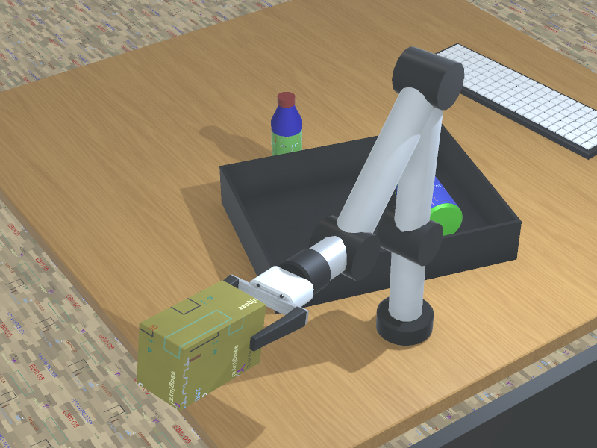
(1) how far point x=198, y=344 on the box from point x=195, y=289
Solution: 1.9 feet
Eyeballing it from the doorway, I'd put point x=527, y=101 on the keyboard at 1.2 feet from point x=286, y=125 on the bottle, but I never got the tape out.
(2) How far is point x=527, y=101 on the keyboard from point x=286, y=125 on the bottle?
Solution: 1.7 feet
